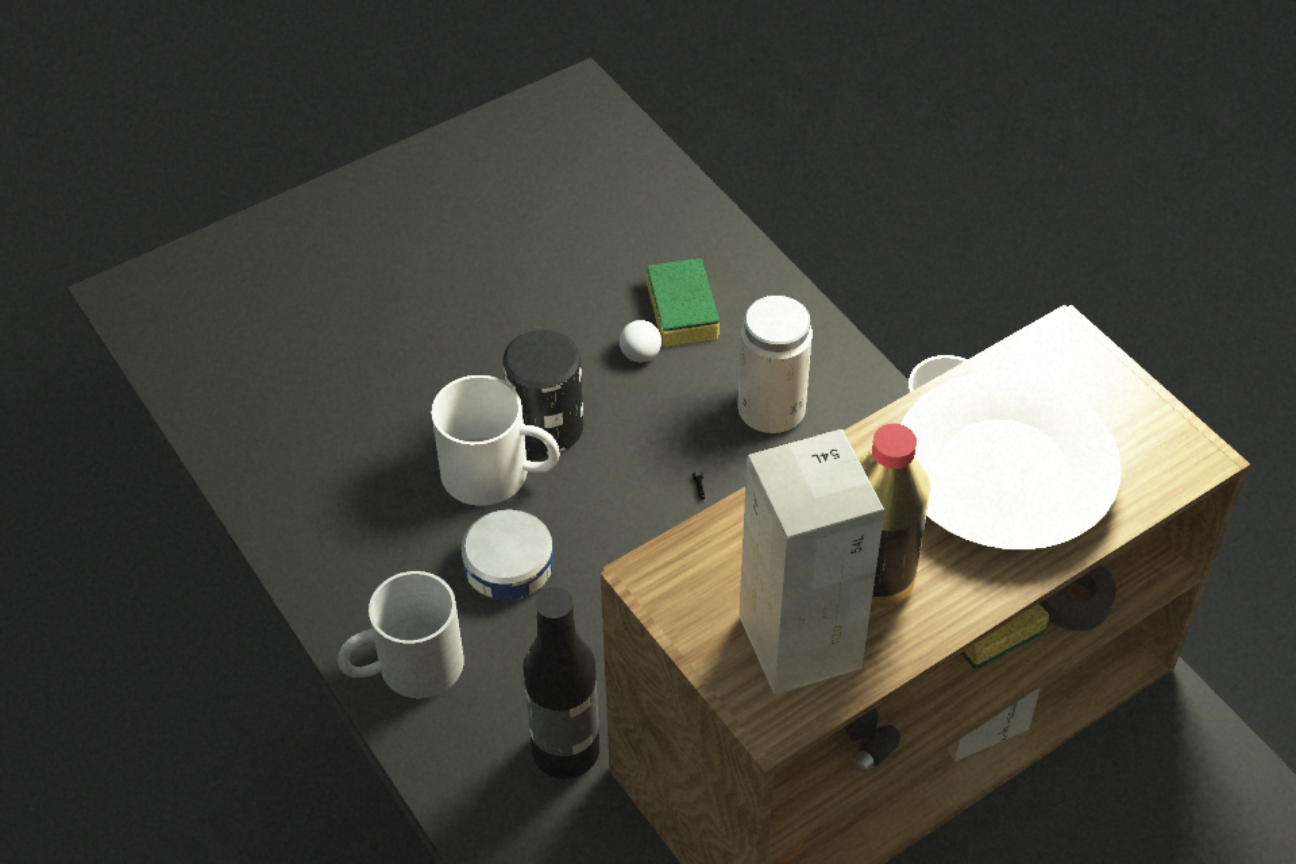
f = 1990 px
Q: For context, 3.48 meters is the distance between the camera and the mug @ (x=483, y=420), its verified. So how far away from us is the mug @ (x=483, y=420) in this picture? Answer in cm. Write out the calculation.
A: Distance = 348.0 cm (from the question)
So the depth is 348.0 cm.
